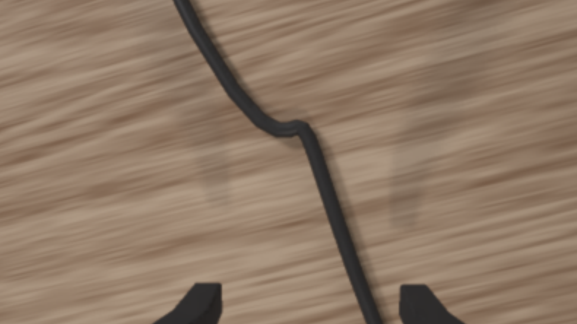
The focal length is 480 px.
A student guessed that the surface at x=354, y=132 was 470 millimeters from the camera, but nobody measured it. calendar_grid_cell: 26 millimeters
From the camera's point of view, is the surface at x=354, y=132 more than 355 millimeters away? No
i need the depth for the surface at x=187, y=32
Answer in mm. 200
